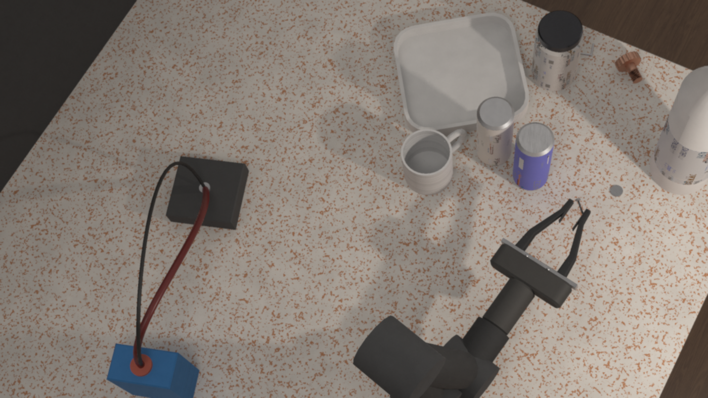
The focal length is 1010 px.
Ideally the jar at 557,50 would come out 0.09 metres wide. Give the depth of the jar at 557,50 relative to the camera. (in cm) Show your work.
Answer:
Actual size ≈ 6.7 cm
Edge pixels: (534, 47), (580, 54)
Size in pixels = √((580 − 534)² + (54 − 47)²) = 47 px
Depth = focal length × actual size ÷ size in pixels = 1010 × 6.7 ÷ 47 = 144.0 cm
